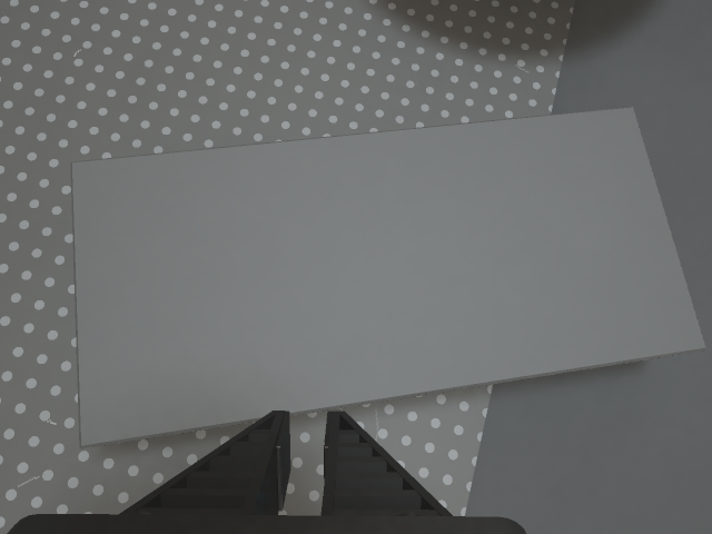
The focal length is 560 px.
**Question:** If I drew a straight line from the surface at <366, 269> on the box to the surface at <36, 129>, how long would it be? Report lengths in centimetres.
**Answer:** 13.5 cm

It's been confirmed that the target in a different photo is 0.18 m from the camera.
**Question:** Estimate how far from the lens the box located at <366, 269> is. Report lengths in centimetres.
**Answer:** 17 cm

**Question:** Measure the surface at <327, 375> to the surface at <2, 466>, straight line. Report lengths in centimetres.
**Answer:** 10.8 cm

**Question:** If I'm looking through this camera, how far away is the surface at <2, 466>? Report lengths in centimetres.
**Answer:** 17.5 cm

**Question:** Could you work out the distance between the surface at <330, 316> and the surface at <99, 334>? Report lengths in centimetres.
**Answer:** 6.6 cm

